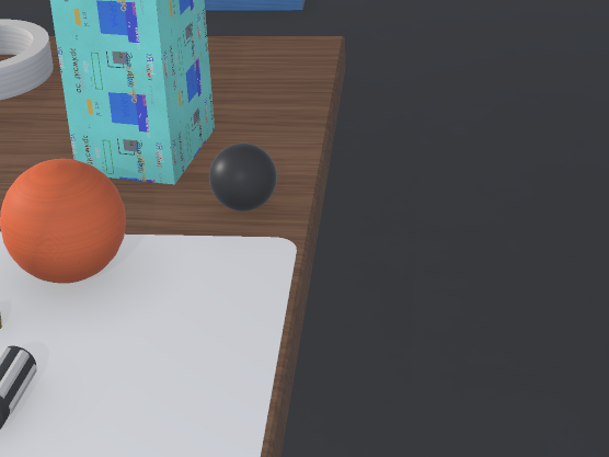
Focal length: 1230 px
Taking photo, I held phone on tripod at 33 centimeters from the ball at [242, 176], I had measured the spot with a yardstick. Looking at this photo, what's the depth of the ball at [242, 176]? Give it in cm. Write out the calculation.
Depth: about 33.0 cm, as given
Answer: 33.0 cm
